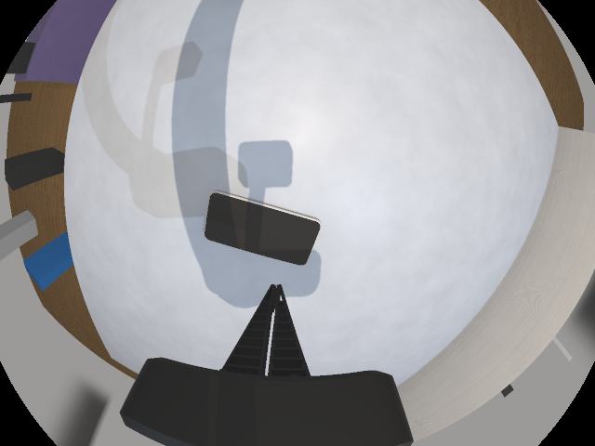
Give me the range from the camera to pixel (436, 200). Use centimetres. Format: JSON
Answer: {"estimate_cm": 25.1}
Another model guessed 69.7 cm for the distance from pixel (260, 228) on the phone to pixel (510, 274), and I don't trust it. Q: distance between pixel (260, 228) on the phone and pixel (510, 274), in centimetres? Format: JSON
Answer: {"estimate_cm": 64.4}
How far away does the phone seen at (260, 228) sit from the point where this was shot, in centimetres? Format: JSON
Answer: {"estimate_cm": 24.9}
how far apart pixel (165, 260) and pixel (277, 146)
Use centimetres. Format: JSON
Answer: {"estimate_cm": 24.3}
